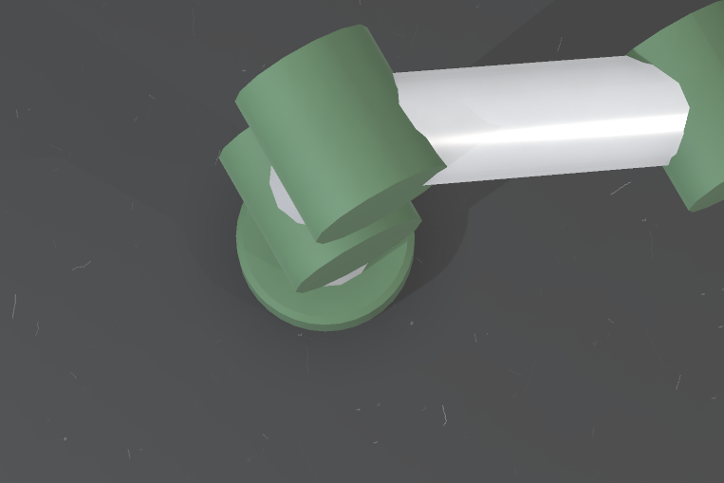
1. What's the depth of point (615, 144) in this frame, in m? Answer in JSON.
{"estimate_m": 2.31}
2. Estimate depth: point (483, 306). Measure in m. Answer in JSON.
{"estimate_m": 2.59}
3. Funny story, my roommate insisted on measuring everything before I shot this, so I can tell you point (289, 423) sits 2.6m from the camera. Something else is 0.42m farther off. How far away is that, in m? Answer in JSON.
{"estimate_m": 3.02}
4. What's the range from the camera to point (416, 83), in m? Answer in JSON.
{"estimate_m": 2.31}
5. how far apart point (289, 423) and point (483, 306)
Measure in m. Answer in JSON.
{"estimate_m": 0.14}
